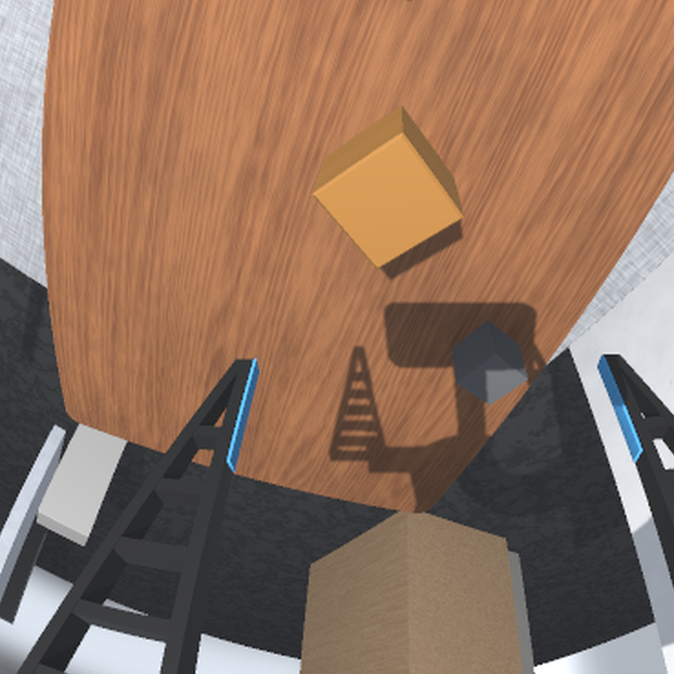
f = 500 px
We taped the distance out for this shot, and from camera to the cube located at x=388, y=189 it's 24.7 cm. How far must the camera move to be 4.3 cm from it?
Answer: 20.4 cm.
